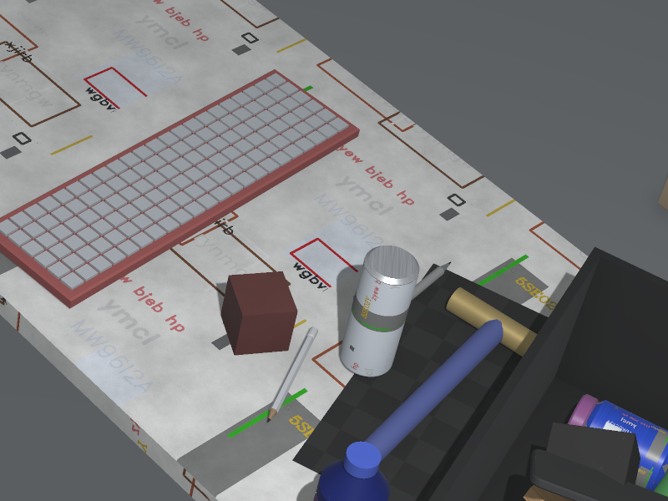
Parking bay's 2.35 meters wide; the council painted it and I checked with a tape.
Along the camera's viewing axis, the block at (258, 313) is 1.87 meters out.
